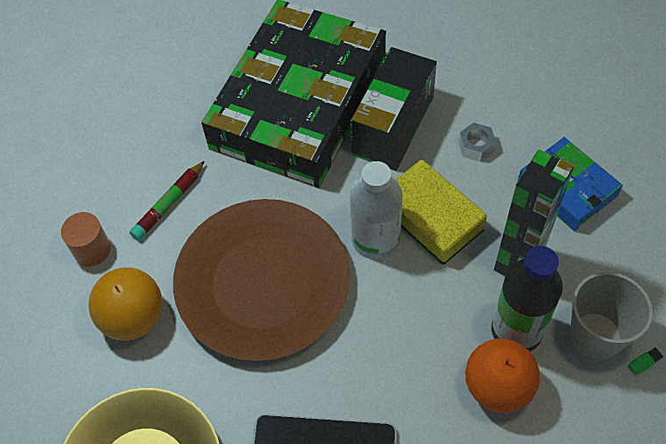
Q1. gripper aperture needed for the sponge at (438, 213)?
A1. Approx. 2.9 in

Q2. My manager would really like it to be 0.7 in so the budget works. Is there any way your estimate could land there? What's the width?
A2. Approx. 2.9 in

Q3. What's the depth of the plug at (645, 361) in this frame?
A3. Approx. 35.7 in

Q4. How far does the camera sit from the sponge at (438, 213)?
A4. Approx. 38.9 in

